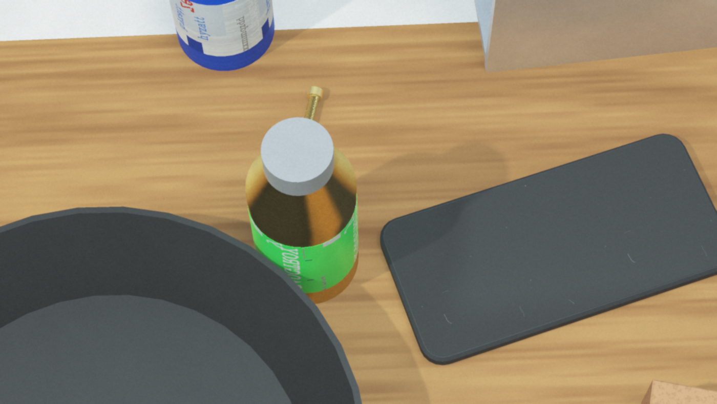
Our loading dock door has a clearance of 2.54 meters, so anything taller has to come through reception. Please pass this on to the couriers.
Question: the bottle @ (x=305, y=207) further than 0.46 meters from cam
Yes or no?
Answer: yes

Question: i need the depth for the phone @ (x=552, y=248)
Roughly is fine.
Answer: about 0.73 meters

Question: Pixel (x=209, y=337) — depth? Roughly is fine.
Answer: about 0.72 meters

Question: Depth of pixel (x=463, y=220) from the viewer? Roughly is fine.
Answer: about 0.74 meters

